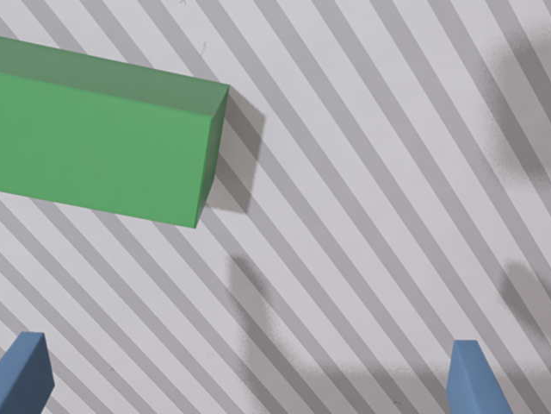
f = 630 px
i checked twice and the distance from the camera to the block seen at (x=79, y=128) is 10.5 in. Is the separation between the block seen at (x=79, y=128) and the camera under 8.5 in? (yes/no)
No.
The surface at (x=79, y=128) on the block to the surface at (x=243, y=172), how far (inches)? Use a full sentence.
The segment joining the surface at (x=79, y=128) on the block and the surface at (x=243, y=172) has a length of 3.8 in.
